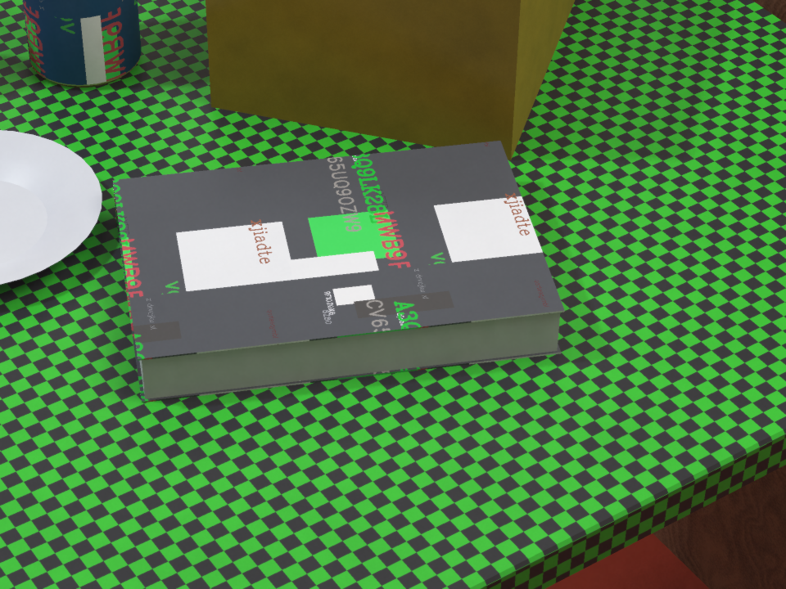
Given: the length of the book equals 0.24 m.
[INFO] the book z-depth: 1.21 m
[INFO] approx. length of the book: 0.24 m
